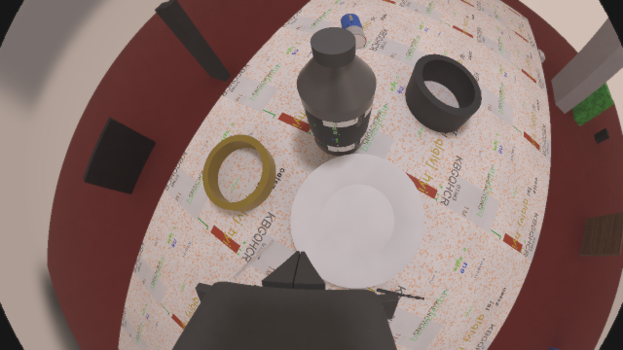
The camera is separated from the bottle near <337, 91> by 14 centimetres.
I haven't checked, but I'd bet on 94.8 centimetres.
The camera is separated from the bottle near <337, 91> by 14 centimetres.
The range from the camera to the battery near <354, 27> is 25.7 centimetres.
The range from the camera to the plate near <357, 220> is 22.3 centimetres.
